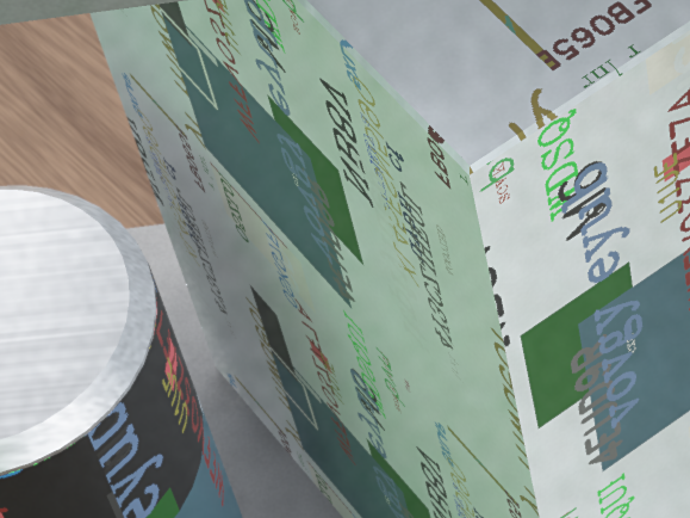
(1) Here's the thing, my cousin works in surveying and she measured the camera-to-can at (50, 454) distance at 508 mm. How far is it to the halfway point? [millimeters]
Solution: 254 mm.
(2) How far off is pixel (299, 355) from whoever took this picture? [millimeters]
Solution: 570 mm.
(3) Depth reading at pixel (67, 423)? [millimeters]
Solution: 508 mm.
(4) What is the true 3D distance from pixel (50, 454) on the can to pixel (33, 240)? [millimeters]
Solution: 46 mm.
